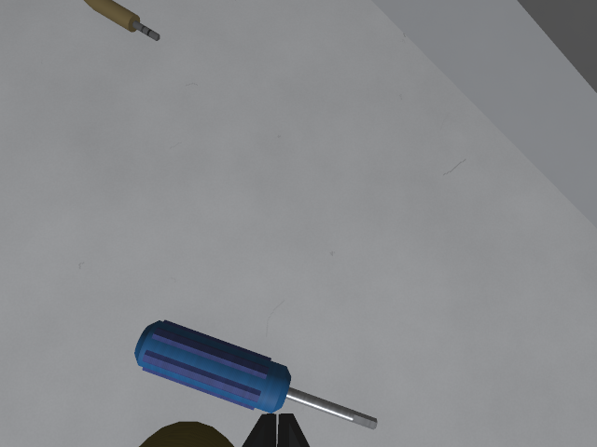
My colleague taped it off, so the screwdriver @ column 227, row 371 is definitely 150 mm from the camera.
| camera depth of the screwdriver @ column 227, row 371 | 150 mm |
